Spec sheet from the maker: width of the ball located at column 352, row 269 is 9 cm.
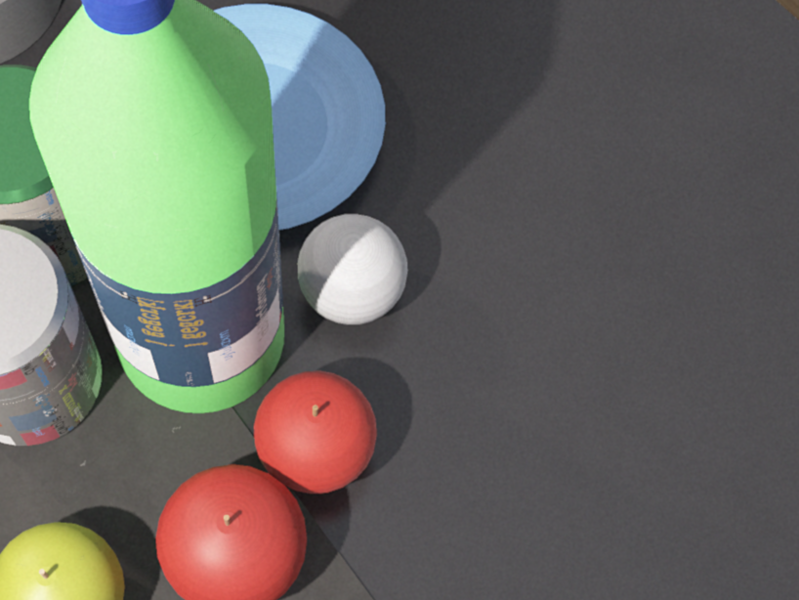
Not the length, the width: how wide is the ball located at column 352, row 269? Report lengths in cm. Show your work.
Actual size = 9.0 cm (from the question)
No estimate is needed, so the answer is 9.0 cm.
